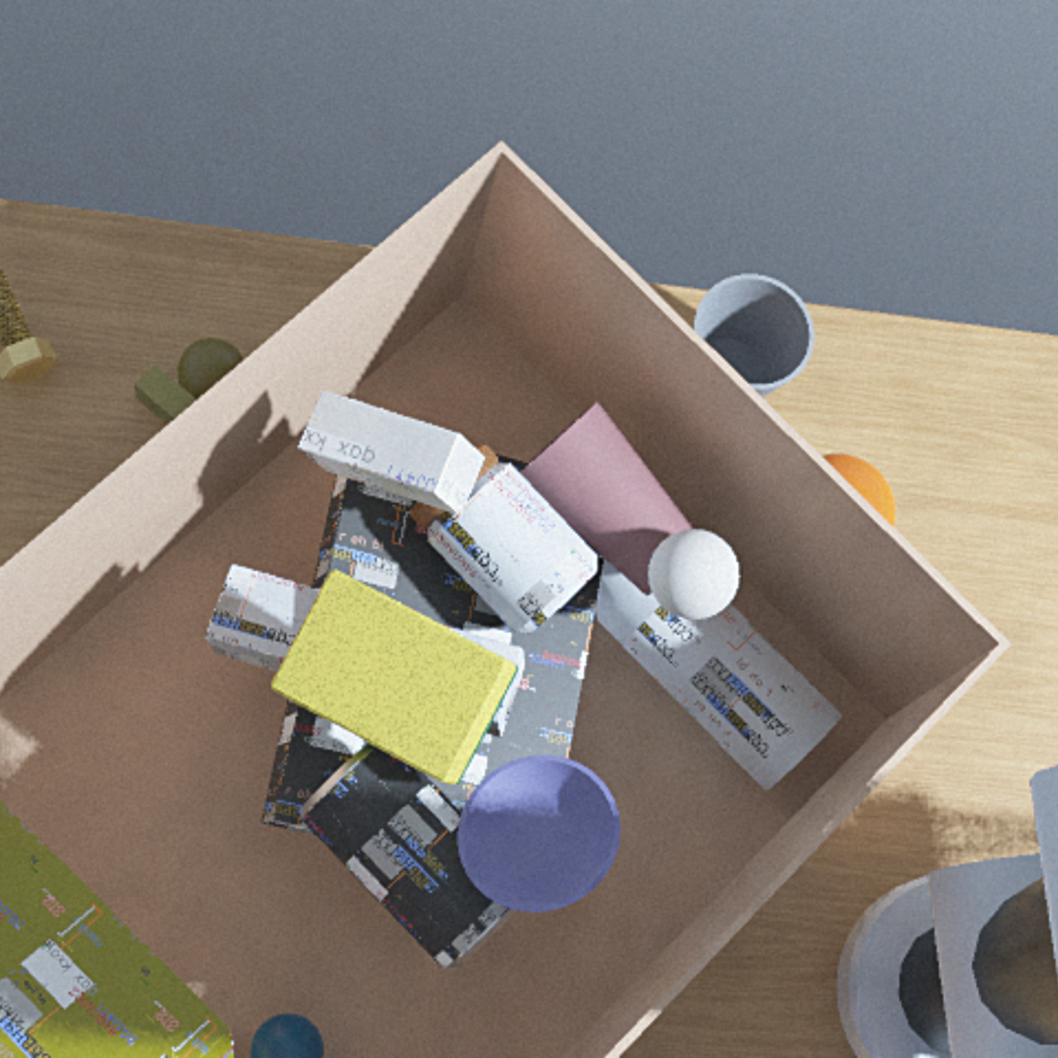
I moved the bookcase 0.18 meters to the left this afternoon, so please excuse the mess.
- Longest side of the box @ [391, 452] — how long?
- roughly 0.1 meters
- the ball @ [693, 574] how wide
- roughly 0.05 meters
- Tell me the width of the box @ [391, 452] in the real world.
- roughly 0.04 meters
